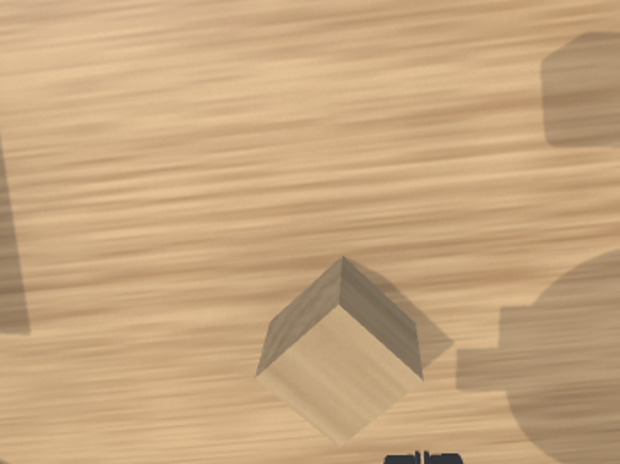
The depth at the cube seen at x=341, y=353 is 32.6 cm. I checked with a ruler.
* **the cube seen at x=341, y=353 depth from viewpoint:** 32.6 cm
